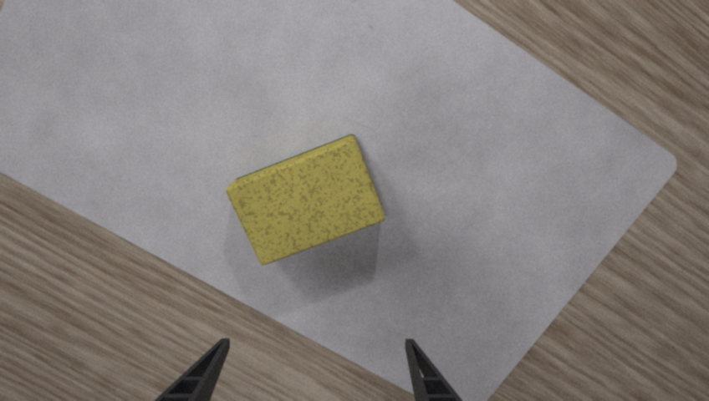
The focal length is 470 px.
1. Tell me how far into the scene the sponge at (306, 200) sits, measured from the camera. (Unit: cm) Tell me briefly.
34.7 cm or so.
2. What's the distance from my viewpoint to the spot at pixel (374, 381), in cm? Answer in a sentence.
The camera is 42.8 cm from the spot at pixel (374, 381).
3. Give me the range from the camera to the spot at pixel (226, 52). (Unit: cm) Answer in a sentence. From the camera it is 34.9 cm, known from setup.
The camera is 34.9 cm from the spot at pixel (226, 52).
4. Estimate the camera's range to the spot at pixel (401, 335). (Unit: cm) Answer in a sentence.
That's 41.4 cm.
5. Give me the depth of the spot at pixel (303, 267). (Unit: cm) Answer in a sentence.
It's 39.6 cm away.
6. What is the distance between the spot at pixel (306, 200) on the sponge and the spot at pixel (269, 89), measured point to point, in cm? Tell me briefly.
Straight line: 8.9 cm.
